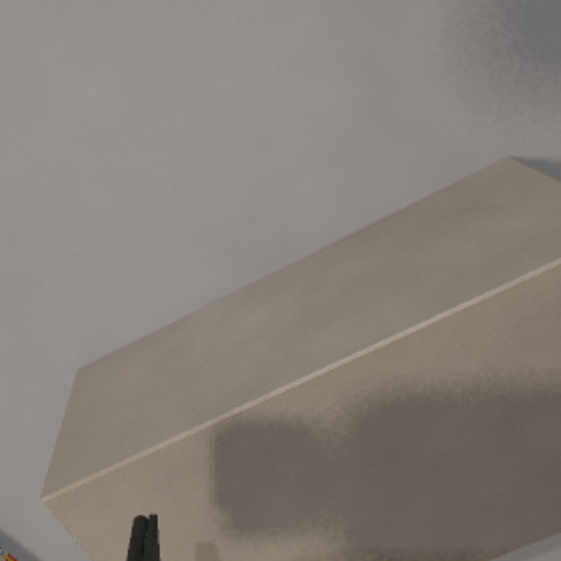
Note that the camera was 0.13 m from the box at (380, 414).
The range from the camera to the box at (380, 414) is 0.13 m.
